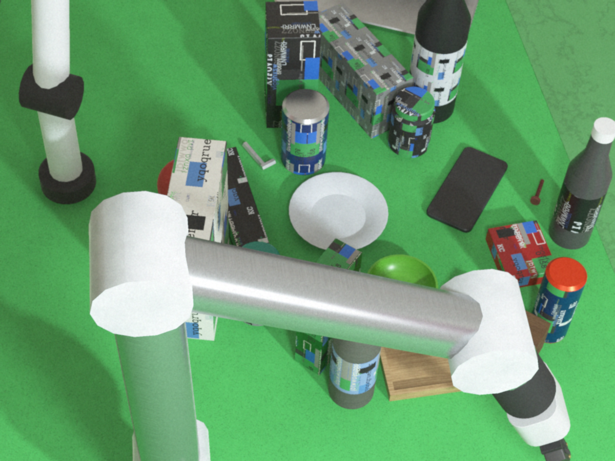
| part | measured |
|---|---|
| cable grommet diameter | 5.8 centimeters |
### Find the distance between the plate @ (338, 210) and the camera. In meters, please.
1.816 metres

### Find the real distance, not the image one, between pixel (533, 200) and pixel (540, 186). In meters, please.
0.03 metres

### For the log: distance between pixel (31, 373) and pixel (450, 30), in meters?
0.738 metres

